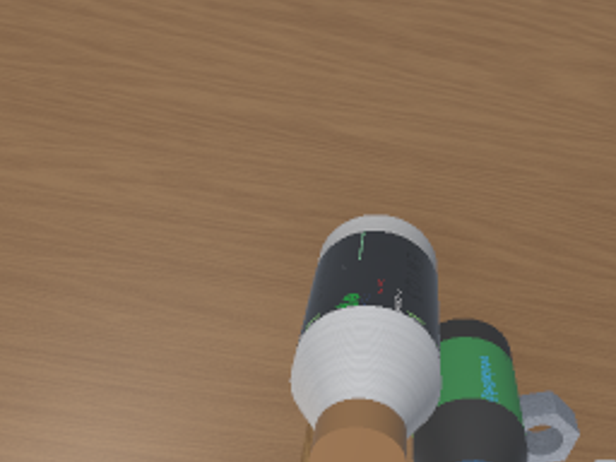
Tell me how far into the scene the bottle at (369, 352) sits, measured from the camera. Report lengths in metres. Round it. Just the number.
0.23
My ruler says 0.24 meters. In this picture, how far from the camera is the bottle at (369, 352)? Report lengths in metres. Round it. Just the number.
0.24
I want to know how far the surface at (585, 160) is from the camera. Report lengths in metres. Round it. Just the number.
0.29
